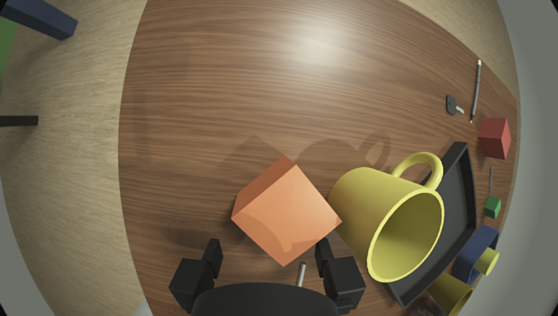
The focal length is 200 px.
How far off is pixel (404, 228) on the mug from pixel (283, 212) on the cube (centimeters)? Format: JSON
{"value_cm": 12.8}
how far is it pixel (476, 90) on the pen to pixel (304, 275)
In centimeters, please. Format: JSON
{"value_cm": 39.4}
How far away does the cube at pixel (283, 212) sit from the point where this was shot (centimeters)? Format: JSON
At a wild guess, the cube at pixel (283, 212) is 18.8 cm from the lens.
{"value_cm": 12.5}
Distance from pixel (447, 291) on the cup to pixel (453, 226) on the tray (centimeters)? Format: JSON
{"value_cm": 11.6}
